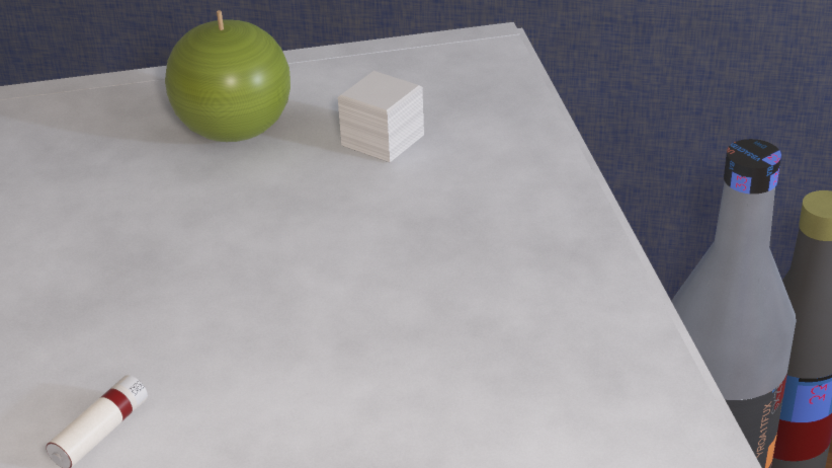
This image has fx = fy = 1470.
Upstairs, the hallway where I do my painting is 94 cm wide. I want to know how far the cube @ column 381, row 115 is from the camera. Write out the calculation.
Real size: about 5.0 cm
Edges: (338, 102), (423, 130)
Apparent size = sqrt((423 - 338)^2 + (130 - 102)^2) = 89 px
Depth = focal length * real size / apparent size = 1470 * 5.0 / 89 = 82.6 cm
